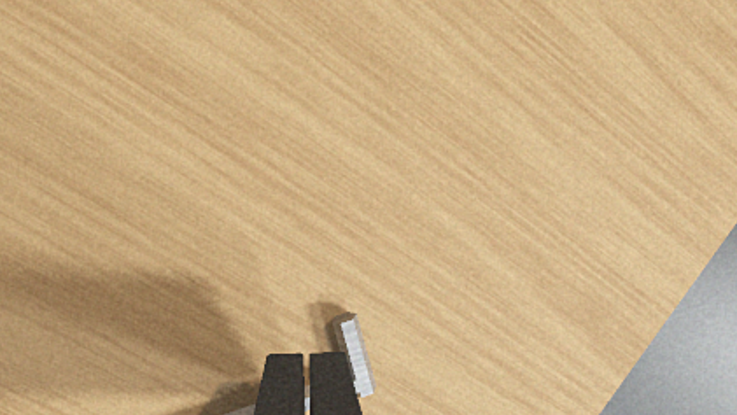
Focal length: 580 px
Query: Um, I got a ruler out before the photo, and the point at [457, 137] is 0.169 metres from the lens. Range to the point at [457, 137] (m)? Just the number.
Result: 0.169
